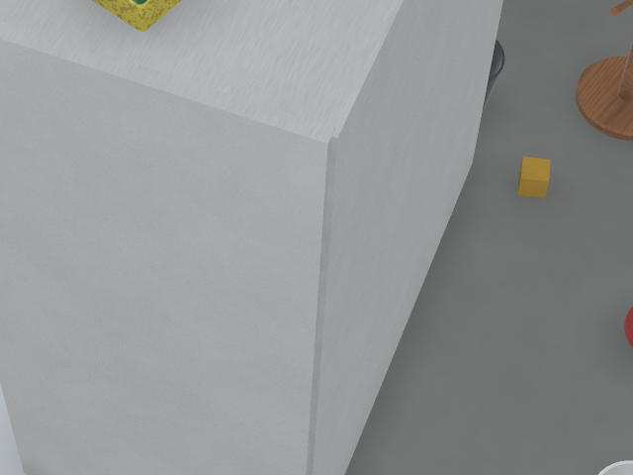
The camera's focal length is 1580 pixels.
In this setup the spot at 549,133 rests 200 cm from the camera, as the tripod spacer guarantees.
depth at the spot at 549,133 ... 200 cm.
